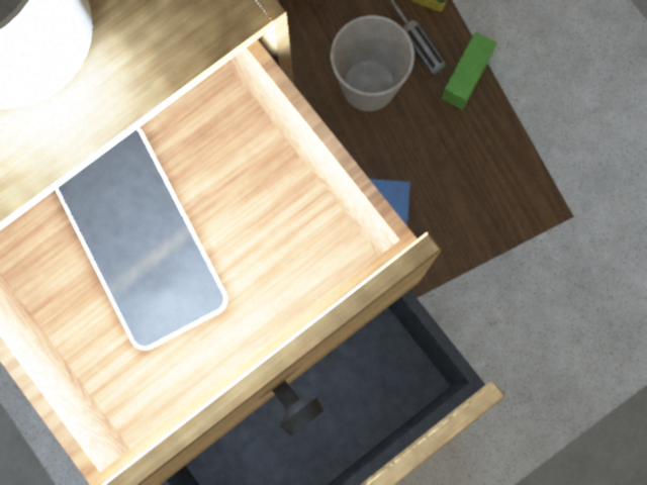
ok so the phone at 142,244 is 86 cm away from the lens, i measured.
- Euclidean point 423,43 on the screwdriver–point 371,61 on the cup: 8 cm
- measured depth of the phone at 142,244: 86 cm
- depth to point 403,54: 143 cm
